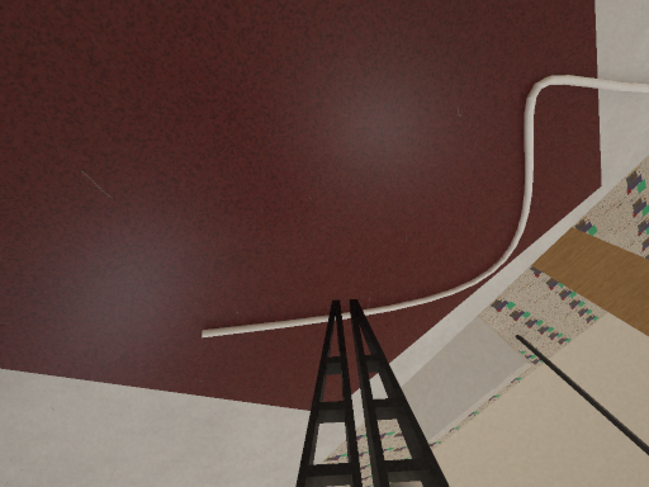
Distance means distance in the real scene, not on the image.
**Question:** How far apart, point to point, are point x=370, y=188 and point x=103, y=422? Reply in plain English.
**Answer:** Taking depth into account, point x=370, y=188 and point x=103, y=422 are 255 mm apart.

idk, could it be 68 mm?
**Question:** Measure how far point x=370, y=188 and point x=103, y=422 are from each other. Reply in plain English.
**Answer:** The distance from point x=370, y=188 to point x=103, y=422 is 255 mm.

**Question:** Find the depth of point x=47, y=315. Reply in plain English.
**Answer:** The camera sees point x=47, y=315 at a depth of 128 mm.

